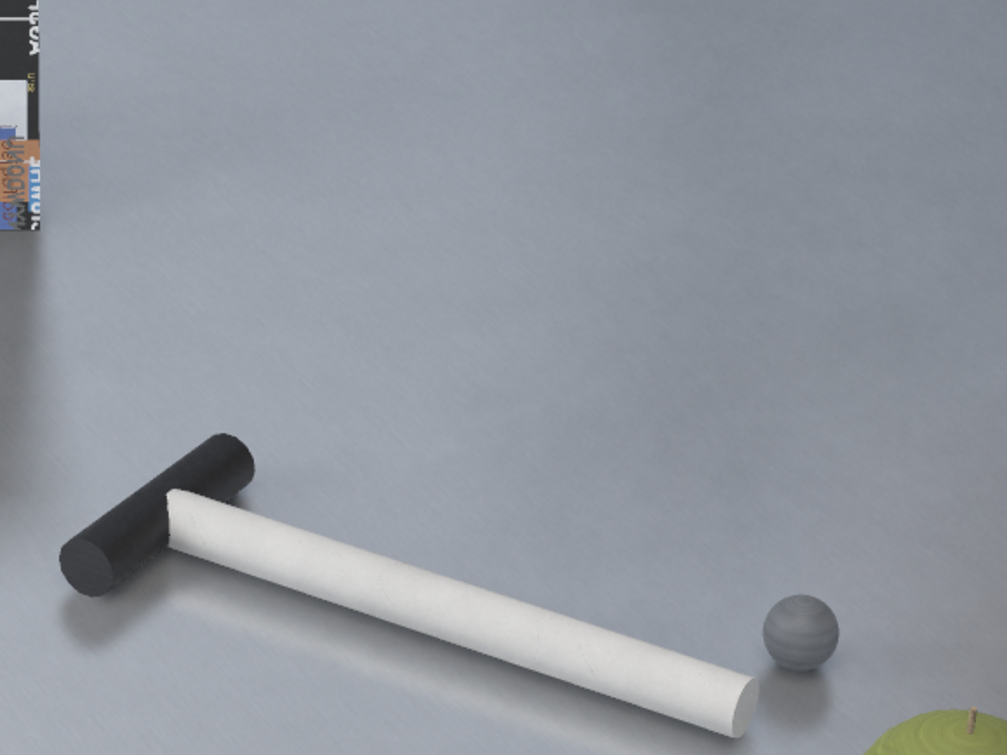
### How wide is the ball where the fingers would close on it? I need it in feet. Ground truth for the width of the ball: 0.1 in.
Roughly 0.1 ft. The 0.1 in figure must have the wrong number or unit.

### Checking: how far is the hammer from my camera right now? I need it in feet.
~4.5 ft

